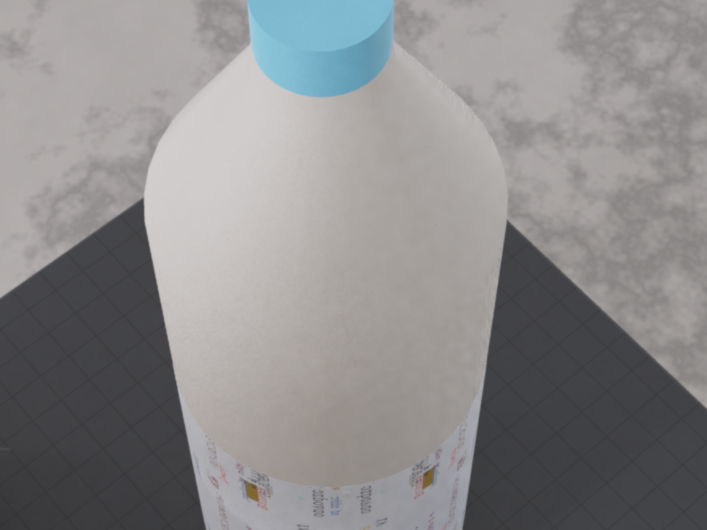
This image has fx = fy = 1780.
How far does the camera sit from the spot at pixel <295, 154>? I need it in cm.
~38.1 centimetres
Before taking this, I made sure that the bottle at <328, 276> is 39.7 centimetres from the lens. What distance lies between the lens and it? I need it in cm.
39.7 centimetres
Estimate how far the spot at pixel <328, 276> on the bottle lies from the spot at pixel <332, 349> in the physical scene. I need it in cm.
~2 centimetres
